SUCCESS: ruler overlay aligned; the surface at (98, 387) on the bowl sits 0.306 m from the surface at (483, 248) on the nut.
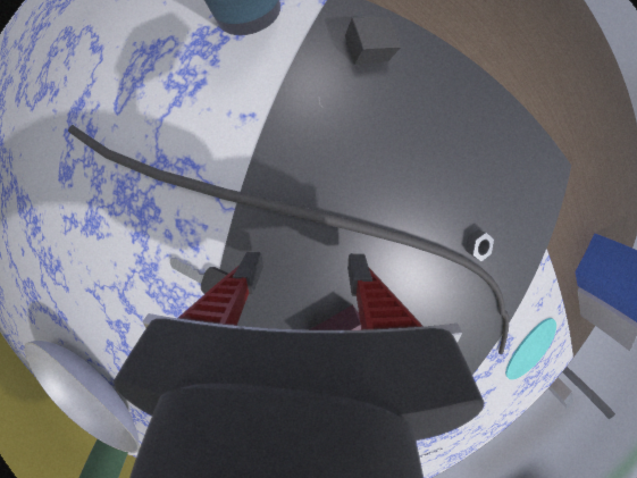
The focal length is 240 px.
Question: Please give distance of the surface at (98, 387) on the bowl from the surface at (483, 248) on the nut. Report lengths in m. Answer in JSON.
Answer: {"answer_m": 0.306}

